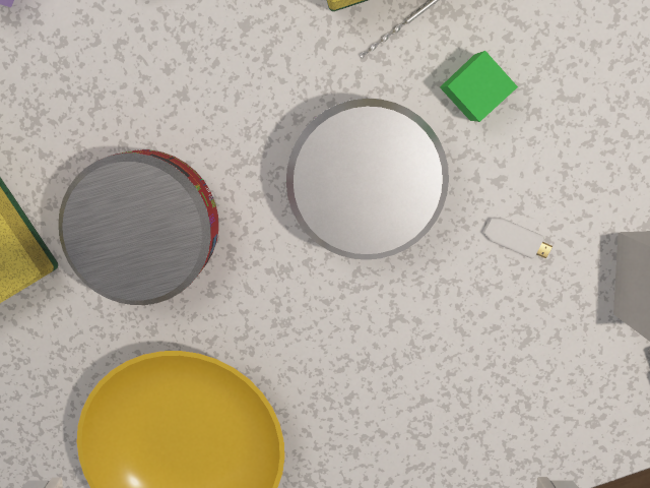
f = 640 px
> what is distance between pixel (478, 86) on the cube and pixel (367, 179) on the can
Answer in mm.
74 millimeters
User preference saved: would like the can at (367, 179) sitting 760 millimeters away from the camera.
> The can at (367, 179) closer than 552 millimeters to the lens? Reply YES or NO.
YES
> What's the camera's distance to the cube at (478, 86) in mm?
336 millimeters
